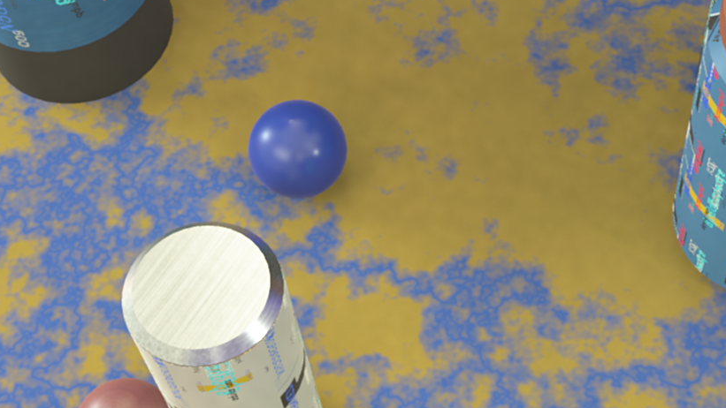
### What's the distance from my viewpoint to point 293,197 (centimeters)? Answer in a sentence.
It's roughly 62.2 cm from the lens.

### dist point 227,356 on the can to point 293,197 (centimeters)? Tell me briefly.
approx 17.4 cm

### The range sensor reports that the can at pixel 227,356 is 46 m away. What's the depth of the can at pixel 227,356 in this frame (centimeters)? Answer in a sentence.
About 45.7 cm, going by the photo. Is 46 m a typo?

